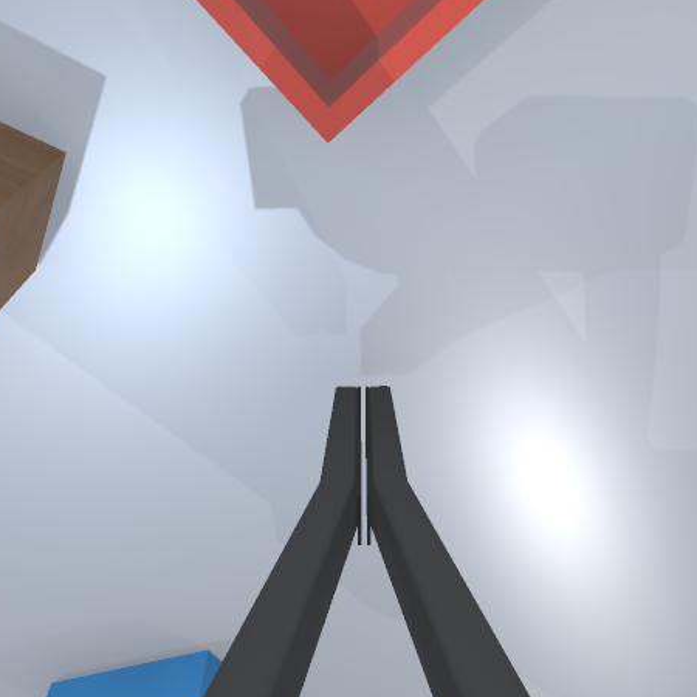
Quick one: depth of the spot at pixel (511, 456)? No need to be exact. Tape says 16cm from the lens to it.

16cm

